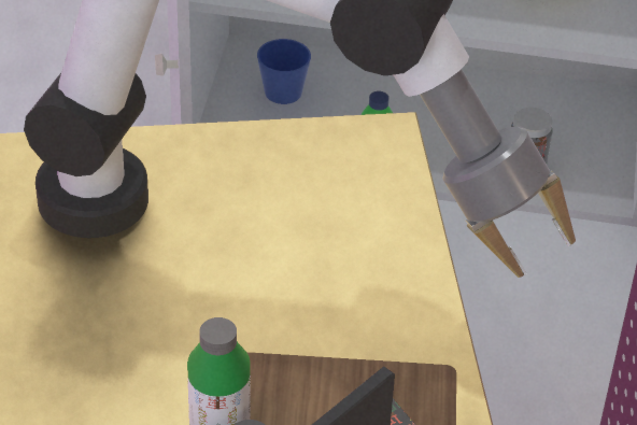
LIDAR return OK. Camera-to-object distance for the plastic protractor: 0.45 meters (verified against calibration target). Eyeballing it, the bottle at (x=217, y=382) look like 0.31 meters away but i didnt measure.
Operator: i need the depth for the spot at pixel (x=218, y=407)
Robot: 1.41 meters
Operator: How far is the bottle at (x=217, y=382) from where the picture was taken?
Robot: 1.39 meters
